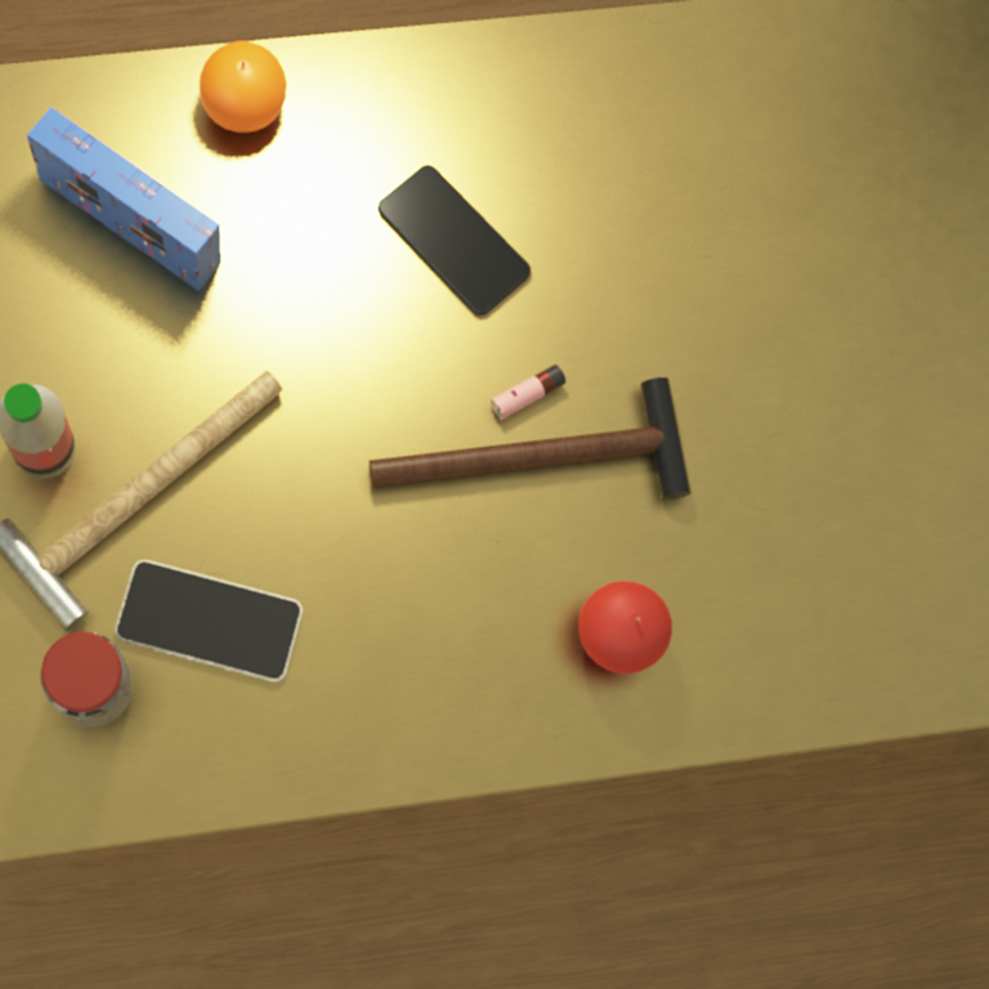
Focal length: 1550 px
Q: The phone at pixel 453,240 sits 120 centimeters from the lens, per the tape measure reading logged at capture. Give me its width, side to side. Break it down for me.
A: Depth ≈ 120.0 cm (from the question)
Edges: (428, 264), (480, 214)
Span in pixels = sqrt((480 - 428)^2 + (264 - 214)^2) = 72 px
Physical span = depth * span in pixels / focal length = 120.0 * 72 / 1550 = 5.6 cm
